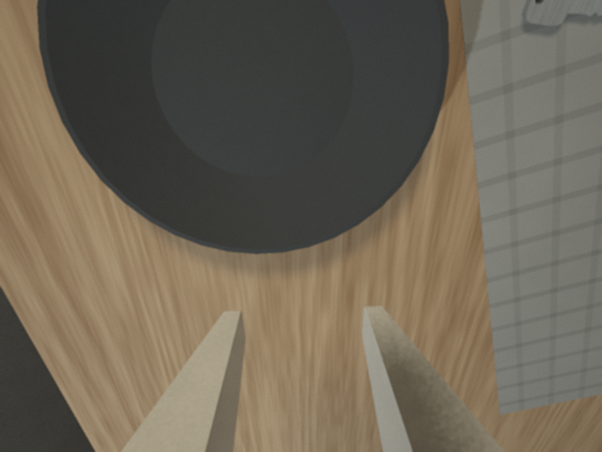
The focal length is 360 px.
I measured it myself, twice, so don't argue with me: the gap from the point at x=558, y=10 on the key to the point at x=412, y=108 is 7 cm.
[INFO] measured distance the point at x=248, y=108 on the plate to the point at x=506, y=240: 16.3 cm.
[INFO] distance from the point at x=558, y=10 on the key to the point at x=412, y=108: 7 cm.
